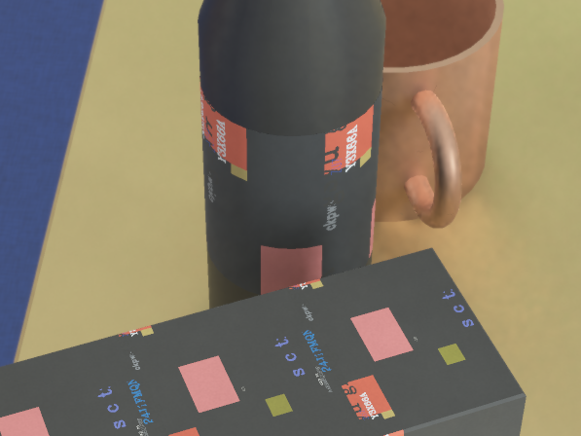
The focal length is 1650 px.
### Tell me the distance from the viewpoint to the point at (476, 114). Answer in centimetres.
64

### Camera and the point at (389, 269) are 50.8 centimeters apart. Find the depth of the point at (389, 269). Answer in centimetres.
50.8

